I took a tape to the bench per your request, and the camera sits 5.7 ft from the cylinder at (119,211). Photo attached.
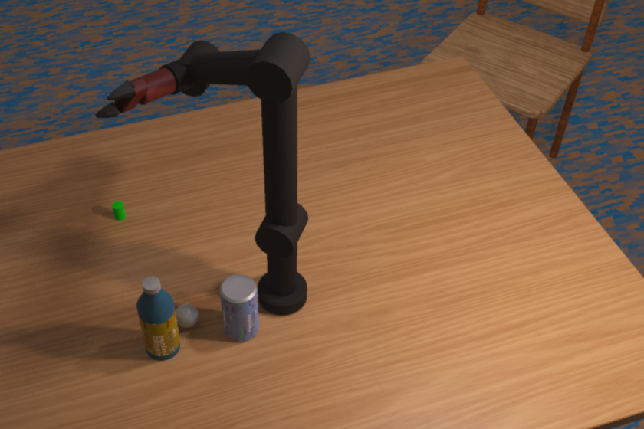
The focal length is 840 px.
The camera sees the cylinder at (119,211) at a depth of 5.7 ft.
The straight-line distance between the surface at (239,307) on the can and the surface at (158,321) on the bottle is 0.5 ft.
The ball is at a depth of 5 ft.
